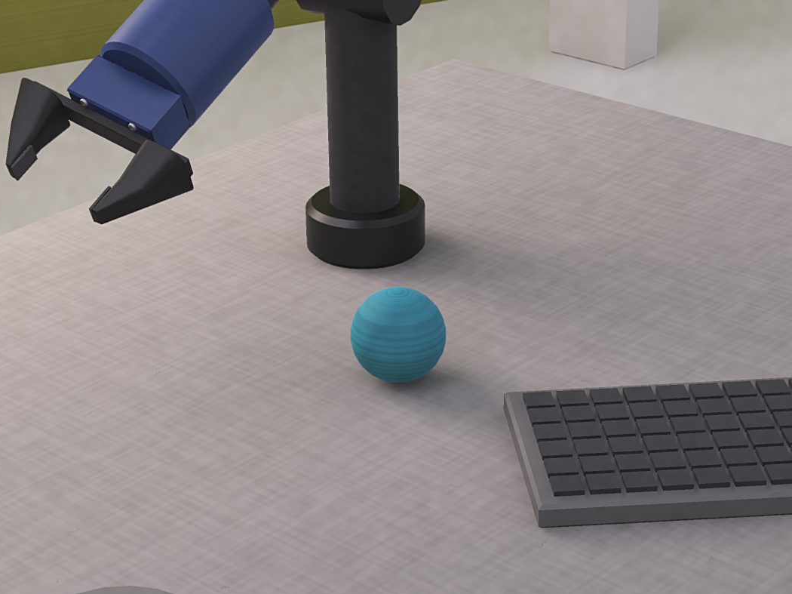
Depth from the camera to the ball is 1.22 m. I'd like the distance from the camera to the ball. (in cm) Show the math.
Depth ≈ 122.0 cm (from the question)
Answer: 122.0 cm
